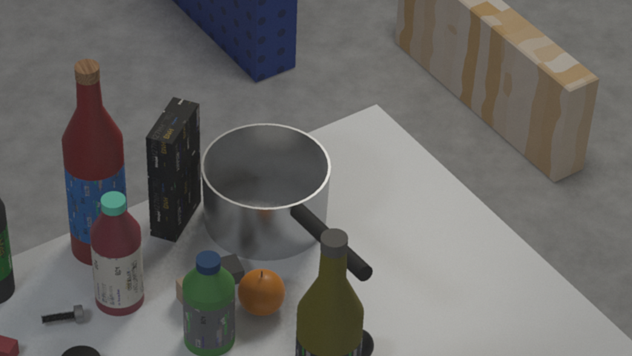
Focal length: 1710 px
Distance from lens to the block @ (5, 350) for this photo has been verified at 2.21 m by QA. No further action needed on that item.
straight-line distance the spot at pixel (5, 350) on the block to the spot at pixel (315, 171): 0.52 m
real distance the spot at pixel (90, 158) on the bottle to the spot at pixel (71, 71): 1.72 m
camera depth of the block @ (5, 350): 2.21 m
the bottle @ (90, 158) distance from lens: 2.23 m
